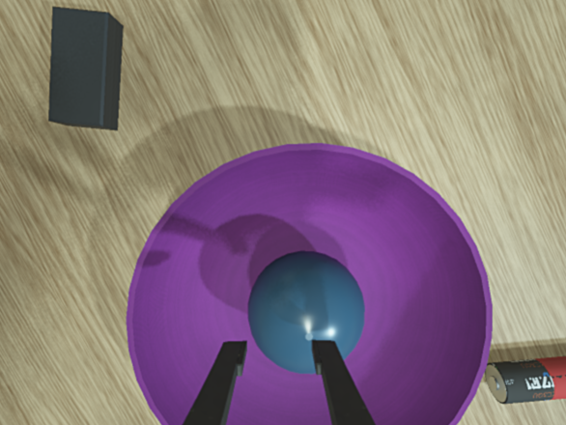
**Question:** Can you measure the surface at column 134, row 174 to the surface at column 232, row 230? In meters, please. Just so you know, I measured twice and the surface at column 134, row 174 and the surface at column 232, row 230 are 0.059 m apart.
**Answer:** 0.059 m.

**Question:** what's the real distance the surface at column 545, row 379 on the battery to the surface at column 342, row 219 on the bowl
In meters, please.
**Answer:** 0.125 m.

